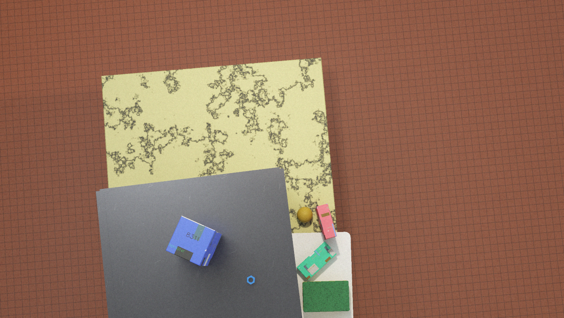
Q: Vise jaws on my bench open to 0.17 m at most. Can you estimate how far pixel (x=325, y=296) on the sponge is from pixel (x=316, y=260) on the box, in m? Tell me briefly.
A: Somewhere around 0.09 m.
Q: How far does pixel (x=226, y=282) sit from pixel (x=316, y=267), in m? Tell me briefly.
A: About 0.44 m.
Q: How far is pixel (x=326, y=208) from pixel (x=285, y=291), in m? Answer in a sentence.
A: I'd say 0.39 m.
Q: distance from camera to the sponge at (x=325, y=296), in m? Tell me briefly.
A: Maybe 2.27 m.
